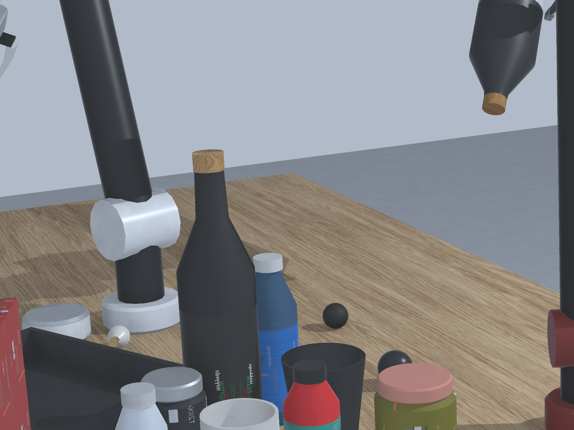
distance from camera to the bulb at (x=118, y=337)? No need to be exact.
About 1.56 m.
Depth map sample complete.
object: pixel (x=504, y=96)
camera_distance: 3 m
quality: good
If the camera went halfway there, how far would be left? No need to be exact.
1.5 m.
